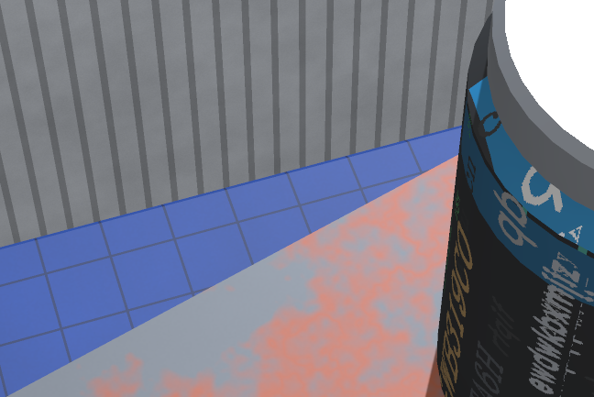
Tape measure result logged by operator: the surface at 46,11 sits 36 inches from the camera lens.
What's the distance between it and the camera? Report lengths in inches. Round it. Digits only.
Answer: 36
